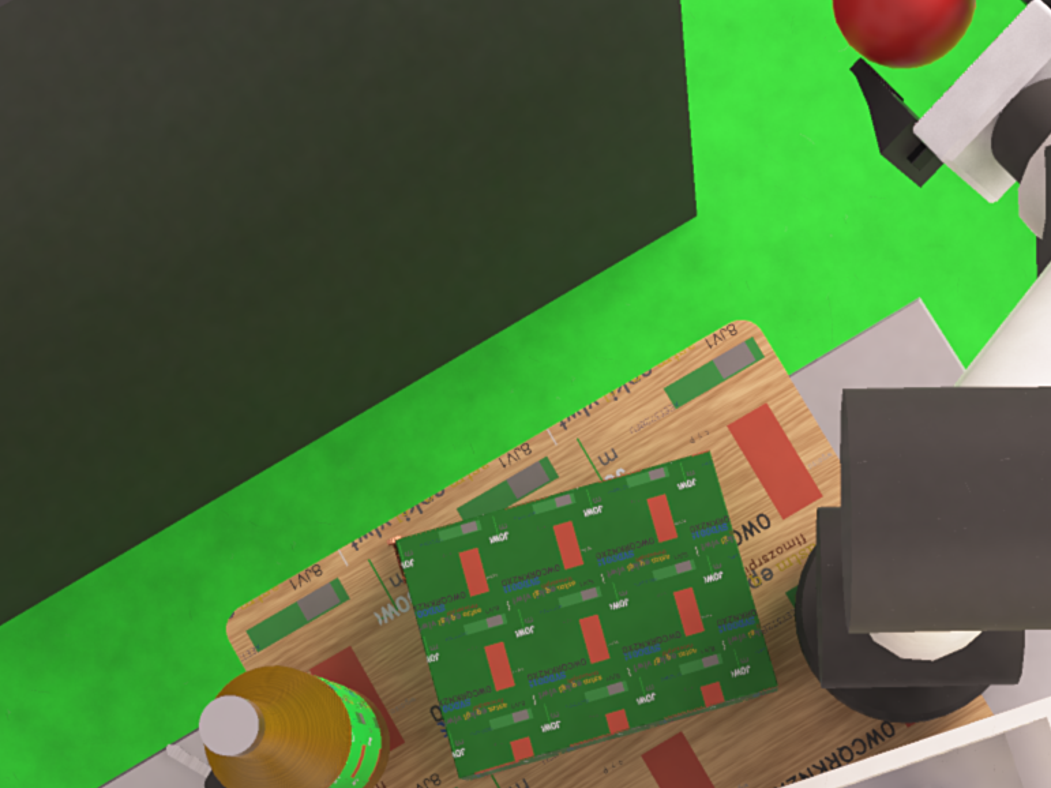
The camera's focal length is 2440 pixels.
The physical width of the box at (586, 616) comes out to 0.2 meters.
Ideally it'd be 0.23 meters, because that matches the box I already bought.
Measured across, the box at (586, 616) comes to 0.2 meters.
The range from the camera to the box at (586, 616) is 1.48 meters.
